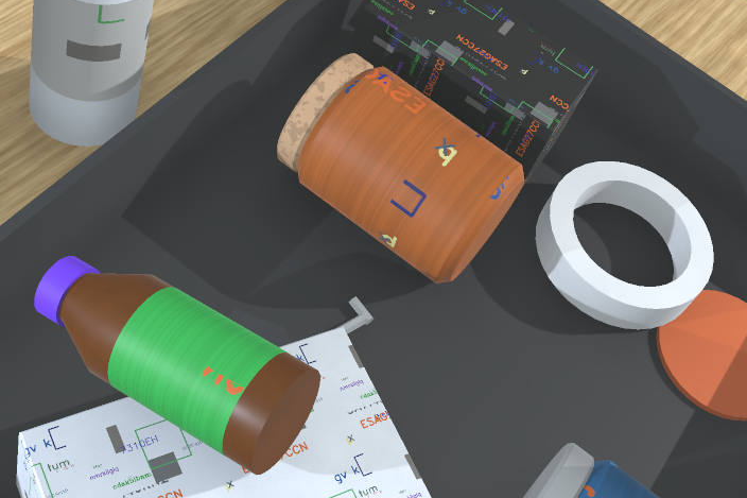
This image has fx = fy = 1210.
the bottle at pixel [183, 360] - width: 5 cm
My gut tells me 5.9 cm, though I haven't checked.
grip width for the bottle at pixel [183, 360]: 5 cm
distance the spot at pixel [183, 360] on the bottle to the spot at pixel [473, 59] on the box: 27.2 cm
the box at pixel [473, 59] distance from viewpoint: 69.8 cm
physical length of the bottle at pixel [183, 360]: 13.5 cm
